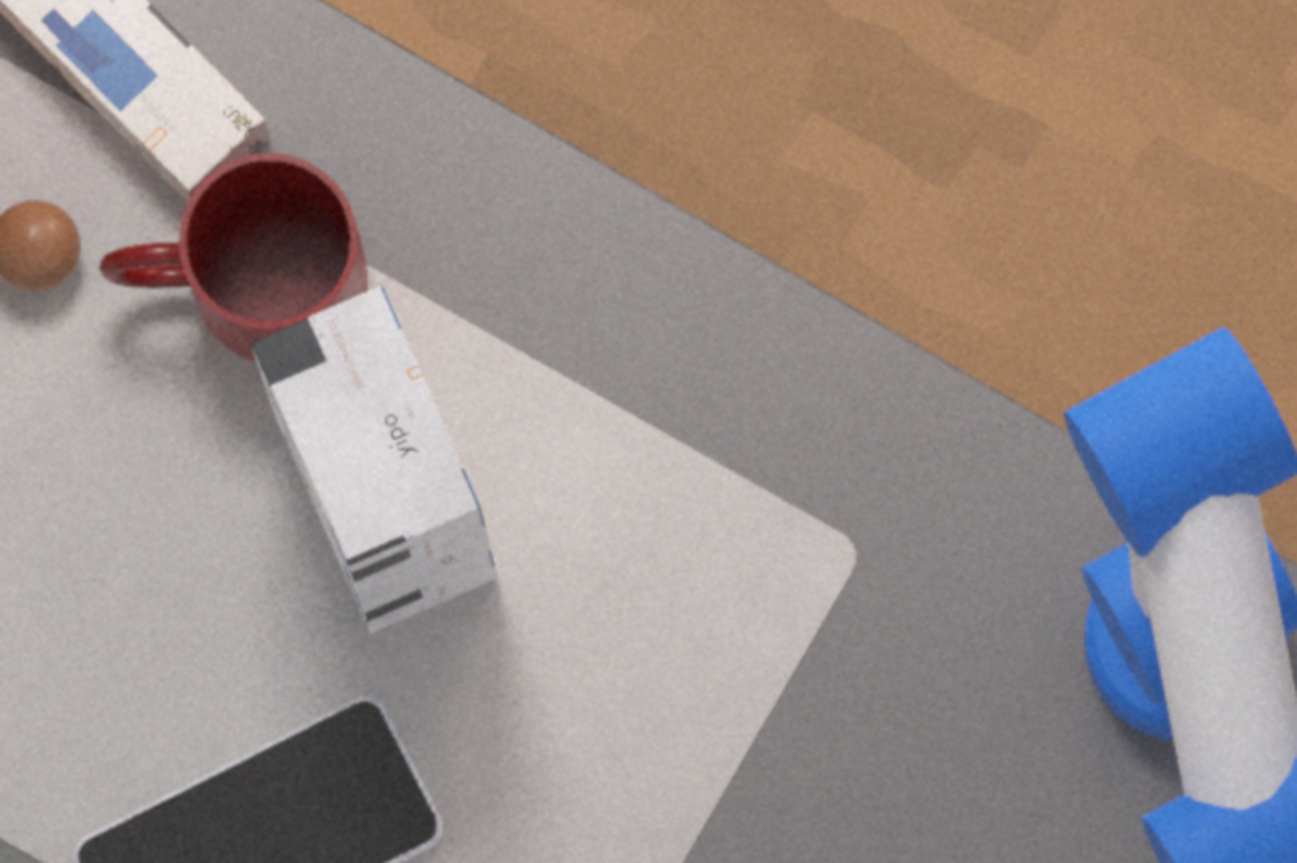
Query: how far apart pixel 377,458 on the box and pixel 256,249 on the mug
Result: 0.7 feet.
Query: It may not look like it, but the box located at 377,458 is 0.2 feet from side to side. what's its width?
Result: 0.2 feet.
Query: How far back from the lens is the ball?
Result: 14 feet.
